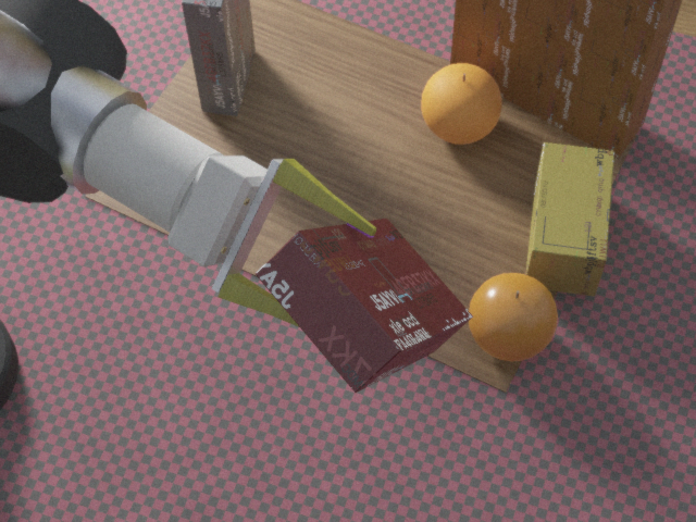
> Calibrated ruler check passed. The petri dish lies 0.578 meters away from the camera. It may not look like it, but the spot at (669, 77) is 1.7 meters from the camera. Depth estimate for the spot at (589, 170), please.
roughly 1.519 meters
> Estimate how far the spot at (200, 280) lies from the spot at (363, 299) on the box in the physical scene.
roughly 0.678 meters
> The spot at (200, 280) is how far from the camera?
roughly 1.555 meters
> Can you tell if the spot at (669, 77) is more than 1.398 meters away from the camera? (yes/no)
yes
